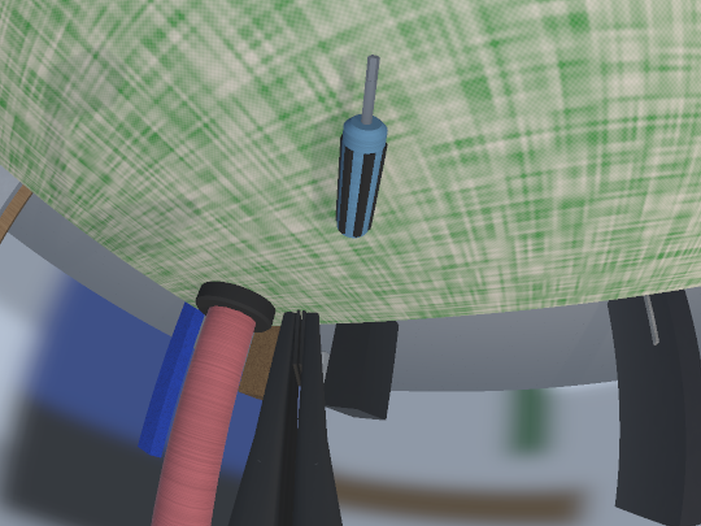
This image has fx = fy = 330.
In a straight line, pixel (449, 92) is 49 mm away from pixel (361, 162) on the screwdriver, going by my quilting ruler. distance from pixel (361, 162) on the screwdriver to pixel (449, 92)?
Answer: 49 mm
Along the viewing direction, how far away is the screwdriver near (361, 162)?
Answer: 135 mm
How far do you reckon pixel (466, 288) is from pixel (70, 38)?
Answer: 310 mm
